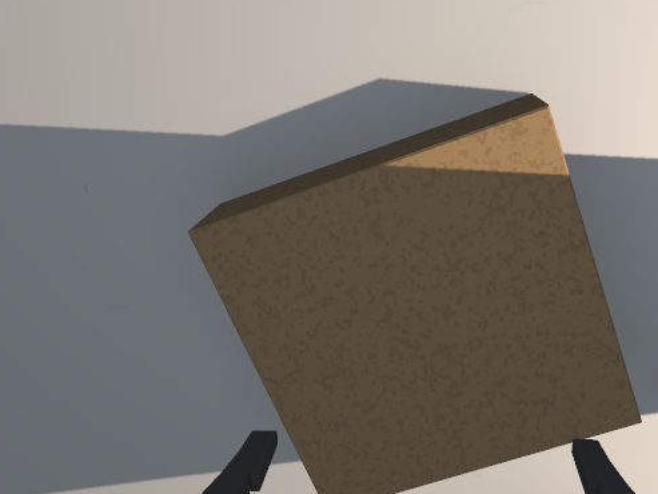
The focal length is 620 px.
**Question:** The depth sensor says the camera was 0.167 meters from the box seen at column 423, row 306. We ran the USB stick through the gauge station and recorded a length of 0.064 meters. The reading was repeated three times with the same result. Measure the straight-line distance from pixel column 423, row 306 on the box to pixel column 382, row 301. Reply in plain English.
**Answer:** I get 0.011 meters.

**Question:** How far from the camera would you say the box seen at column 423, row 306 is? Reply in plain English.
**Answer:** According to the information above, 0.167 meters.

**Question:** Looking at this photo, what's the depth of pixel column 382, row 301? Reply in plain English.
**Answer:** It's 0.168 meters away.

